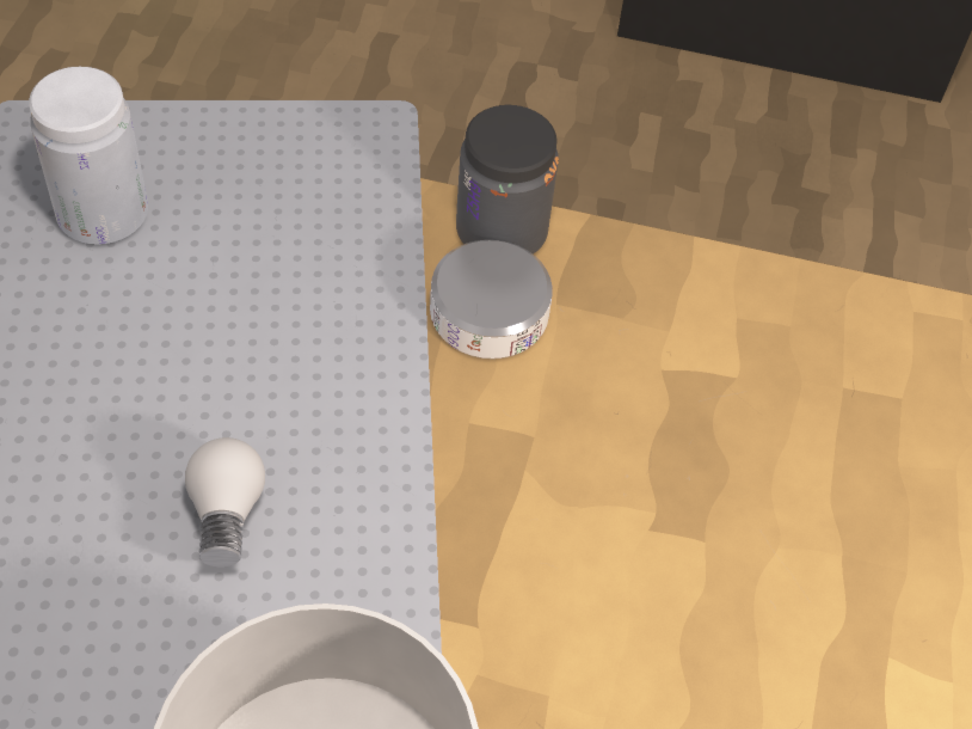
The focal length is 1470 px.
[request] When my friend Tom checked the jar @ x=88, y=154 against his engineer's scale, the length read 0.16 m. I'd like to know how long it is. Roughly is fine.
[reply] 0.16 m
